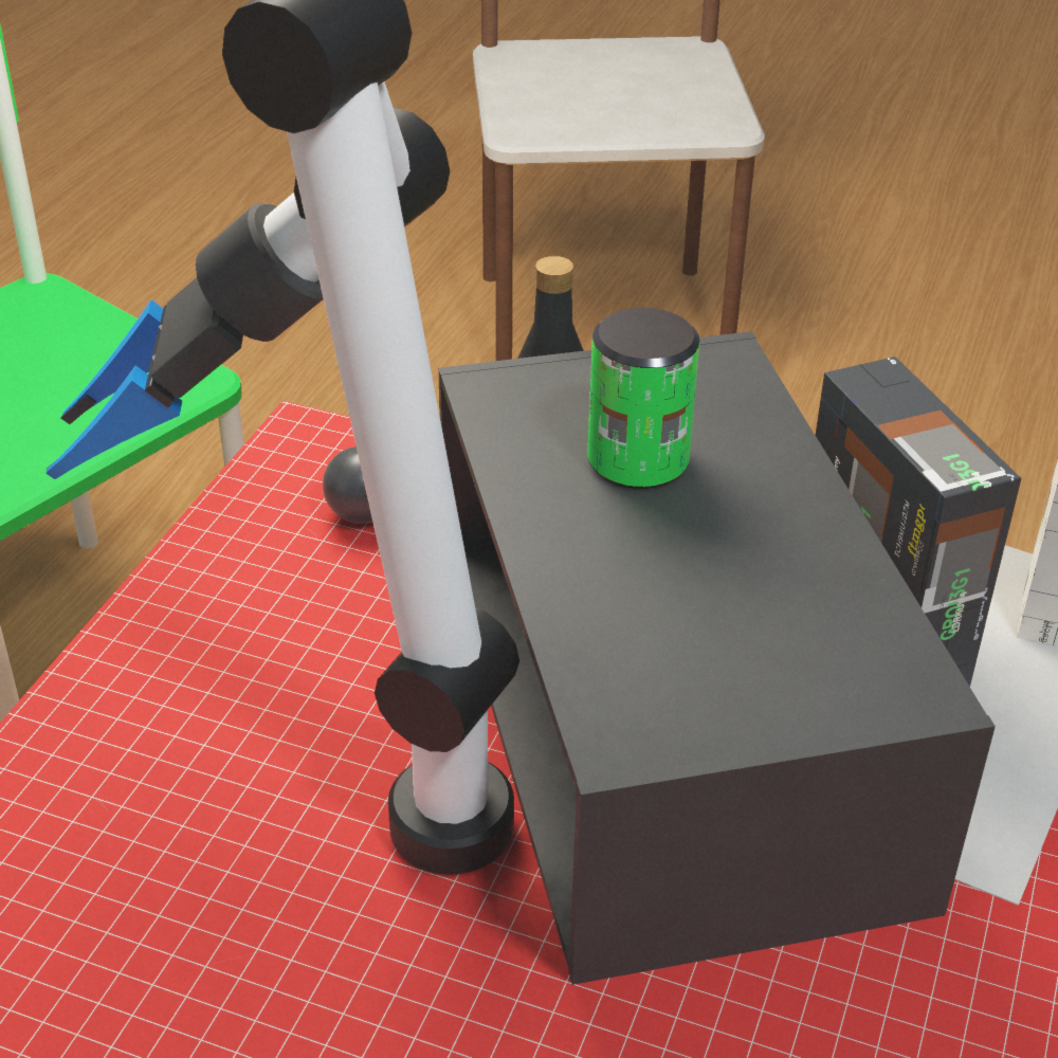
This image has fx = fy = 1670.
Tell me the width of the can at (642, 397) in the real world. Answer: 7.1 cm
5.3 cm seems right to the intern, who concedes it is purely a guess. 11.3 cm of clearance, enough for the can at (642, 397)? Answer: Yep
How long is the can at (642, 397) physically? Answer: 12.6 cm
